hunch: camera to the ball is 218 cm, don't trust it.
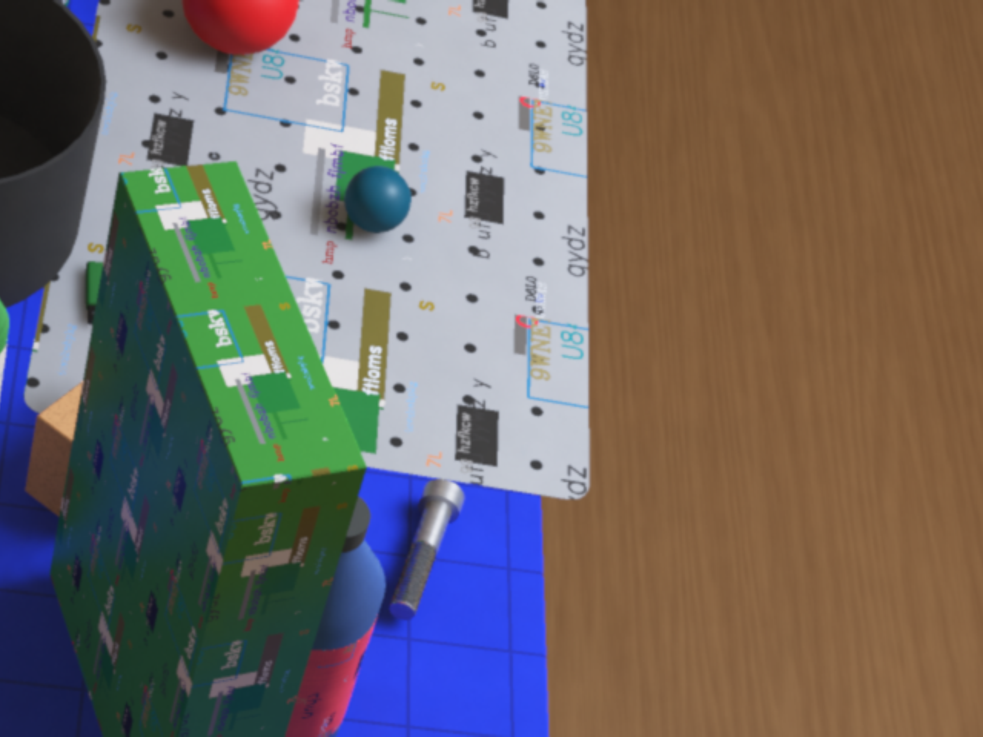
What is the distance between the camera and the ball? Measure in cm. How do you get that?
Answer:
True span ~ 4.1 cm
Endpoints: (354, 222), (400, 176)
Apparent span = sqrt((400 - 354)**2 + (222 - 176)**2) = 65 px
Focal length ~ 2580 px
Depth = focal length * true span / apparent span = 2580 * 4.1 / 65 = 162.7 cm
